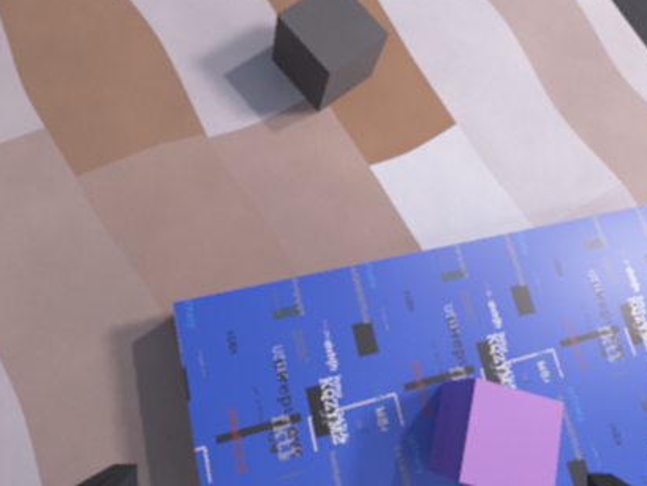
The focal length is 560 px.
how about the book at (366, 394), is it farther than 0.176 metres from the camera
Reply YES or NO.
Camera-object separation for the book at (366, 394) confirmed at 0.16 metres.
NO

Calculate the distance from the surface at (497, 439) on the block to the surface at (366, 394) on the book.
0.038 metres

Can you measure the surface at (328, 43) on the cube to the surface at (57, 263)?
0.107 metres

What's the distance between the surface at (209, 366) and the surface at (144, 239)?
0.049 metres

